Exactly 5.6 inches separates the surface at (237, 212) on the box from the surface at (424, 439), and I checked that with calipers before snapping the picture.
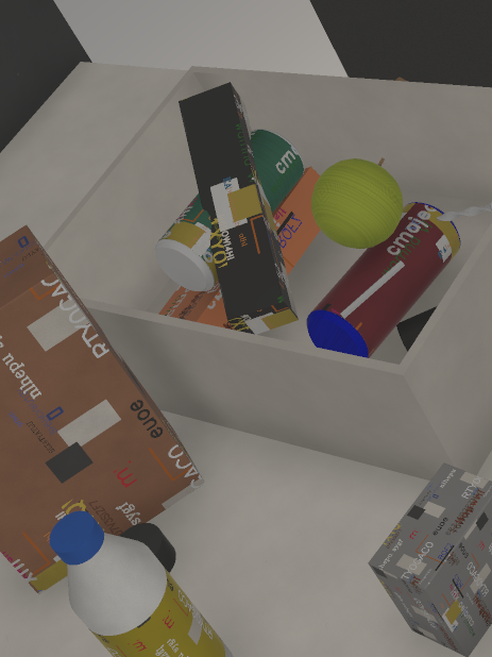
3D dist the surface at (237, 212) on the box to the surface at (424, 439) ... 5.6 inches.
